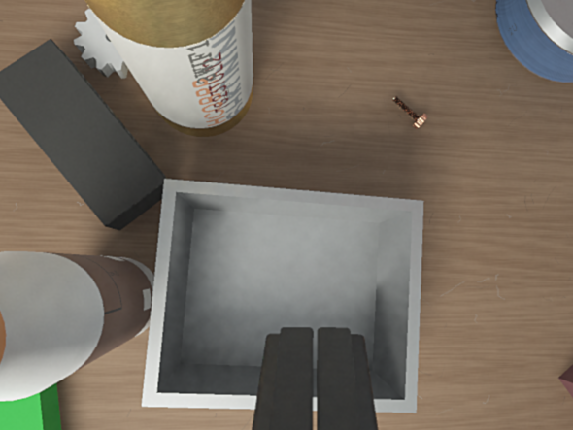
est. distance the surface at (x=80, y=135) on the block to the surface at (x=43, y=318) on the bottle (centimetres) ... 12
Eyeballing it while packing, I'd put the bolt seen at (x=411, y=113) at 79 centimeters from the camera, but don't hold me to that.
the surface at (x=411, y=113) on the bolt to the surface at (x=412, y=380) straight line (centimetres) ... 15
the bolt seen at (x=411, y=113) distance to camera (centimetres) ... 23
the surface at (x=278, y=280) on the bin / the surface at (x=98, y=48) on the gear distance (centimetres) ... 15
